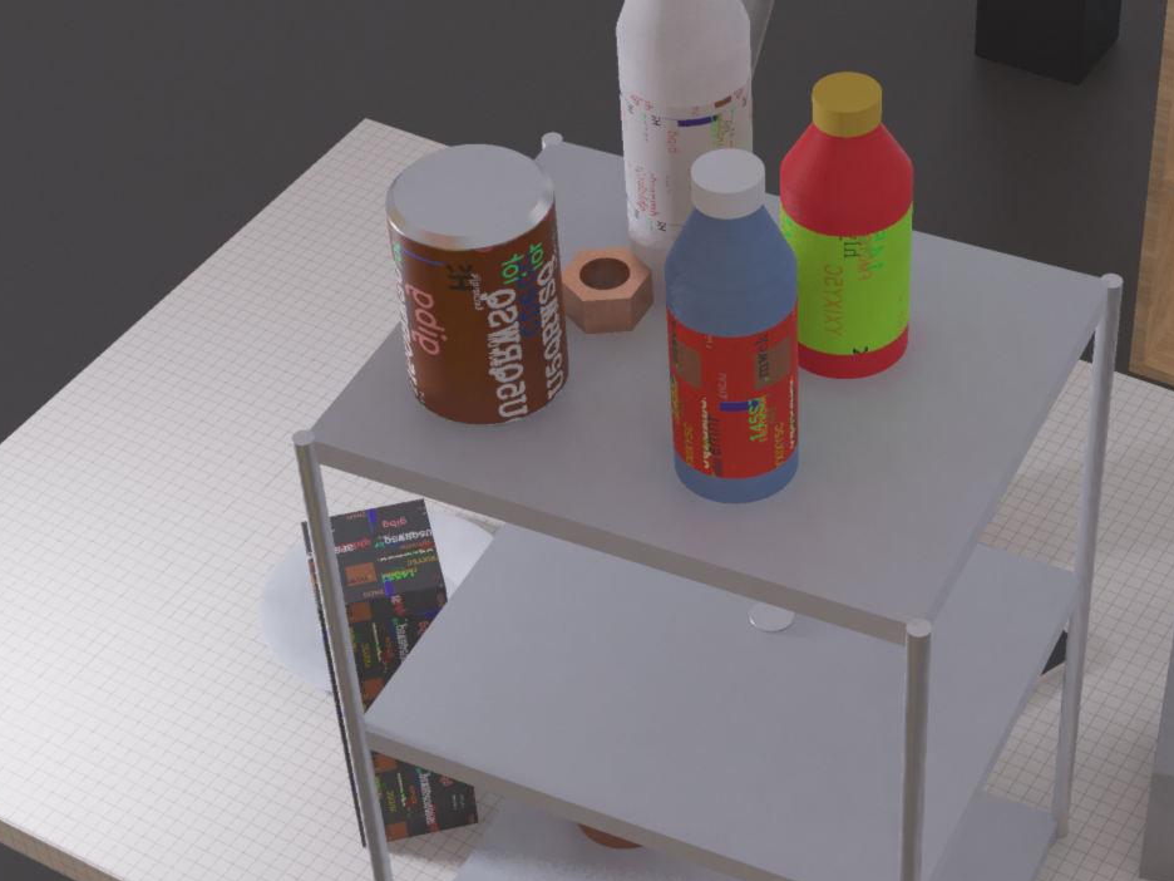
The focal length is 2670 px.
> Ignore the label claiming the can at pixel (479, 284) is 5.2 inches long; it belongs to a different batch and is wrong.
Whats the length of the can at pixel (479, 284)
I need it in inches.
Roughly 5 inches.
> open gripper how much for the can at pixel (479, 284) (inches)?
Roughly 2.9 inches.
